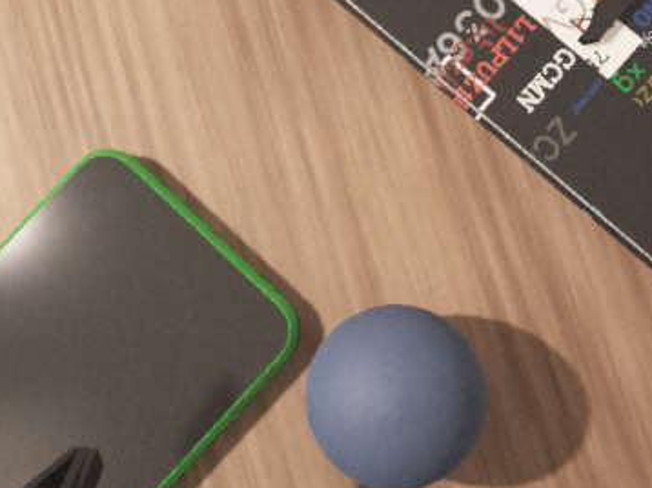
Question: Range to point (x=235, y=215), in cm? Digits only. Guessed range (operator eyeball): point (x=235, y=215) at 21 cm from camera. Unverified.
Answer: 17.3

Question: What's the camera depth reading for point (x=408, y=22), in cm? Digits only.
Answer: 16.1

